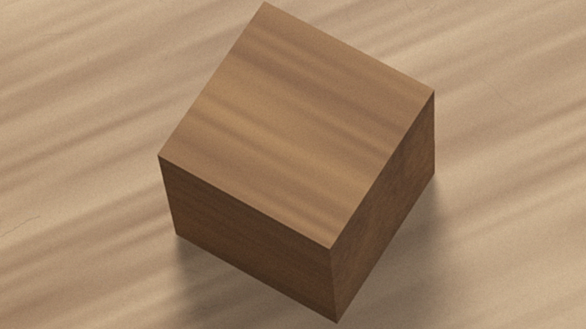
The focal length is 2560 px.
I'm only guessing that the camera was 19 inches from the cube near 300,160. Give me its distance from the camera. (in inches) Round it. 20 inches
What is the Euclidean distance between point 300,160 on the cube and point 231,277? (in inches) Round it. 2 inches
